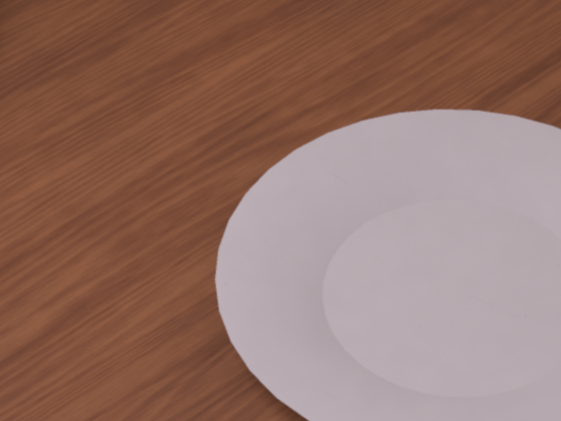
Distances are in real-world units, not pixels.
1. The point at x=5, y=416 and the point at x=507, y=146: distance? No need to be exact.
19 cm
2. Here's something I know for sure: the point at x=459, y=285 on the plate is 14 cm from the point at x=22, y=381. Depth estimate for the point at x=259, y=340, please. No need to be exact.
61 cm
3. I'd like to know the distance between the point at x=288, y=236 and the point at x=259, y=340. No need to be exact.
5 cm
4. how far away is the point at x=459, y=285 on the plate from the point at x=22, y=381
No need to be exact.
14 cm
